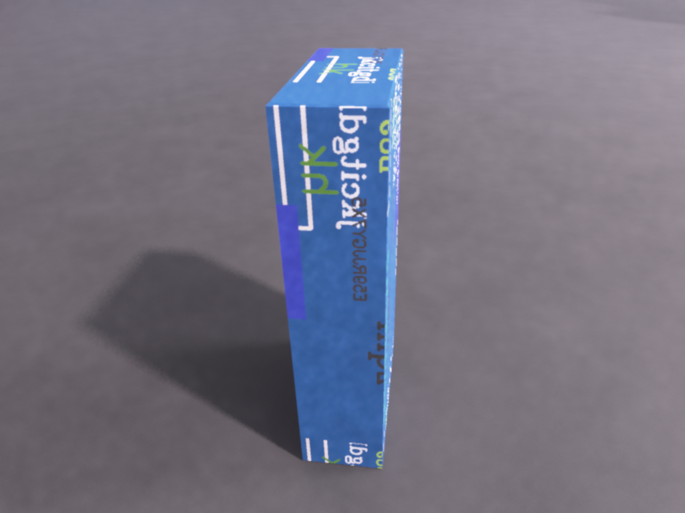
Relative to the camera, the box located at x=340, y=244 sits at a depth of 7.4 inches.
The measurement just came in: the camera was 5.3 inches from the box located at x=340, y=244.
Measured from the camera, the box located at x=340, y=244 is 5.3 inches away.
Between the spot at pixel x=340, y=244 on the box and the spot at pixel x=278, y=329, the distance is 4.8 inches.
